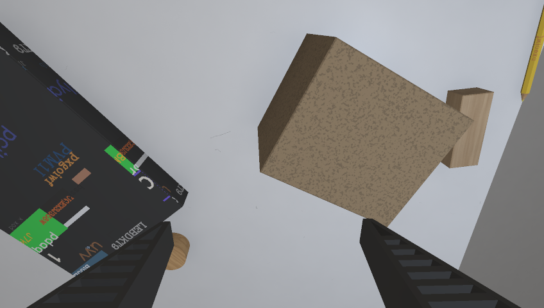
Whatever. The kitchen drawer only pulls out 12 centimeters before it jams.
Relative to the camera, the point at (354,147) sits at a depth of 18.8 centimeters.
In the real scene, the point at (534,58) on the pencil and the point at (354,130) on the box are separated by 21.8 centimeters, point to point.
